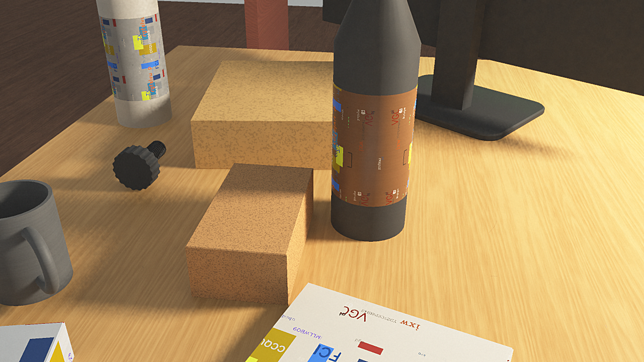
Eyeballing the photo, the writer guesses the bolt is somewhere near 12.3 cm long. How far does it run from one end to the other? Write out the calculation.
Distance: about 64.7 cm
Endpoints: (120, 182), (163, 143)
Span in pixels = sqrt((163 - 120)^2 + (182 - 143)^2) = 58 px
Focal length: about 560 px
Actual span = distance * span in pixels / focal length = 64.7 * 58 / 560 = 6.7 cm
